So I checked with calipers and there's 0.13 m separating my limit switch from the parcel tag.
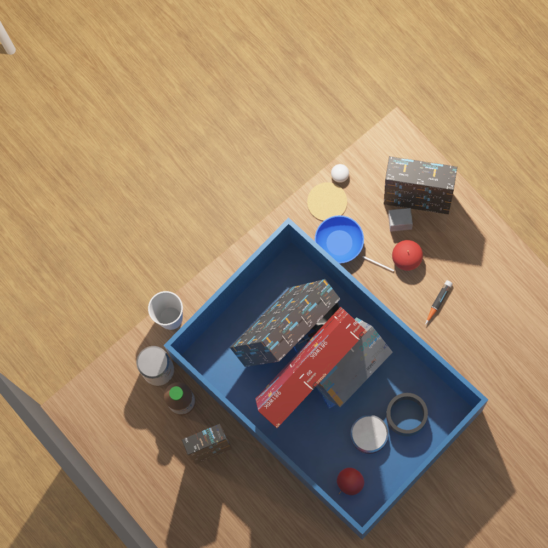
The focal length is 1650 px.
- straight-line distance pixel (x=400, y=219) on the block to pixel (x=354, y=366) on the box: 0.39 m
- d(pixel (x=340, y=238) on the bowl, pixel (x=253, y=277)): 0.22 m
